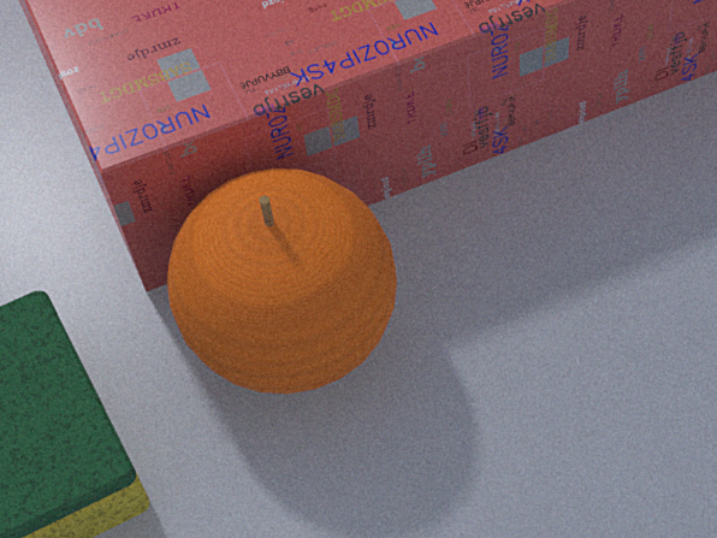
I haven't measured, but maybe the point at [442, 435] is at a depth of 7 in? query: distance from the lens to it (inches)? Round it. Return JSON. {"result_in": 17}
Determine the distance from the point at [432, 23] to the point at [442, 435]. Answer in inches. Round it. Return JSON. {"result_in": 4}
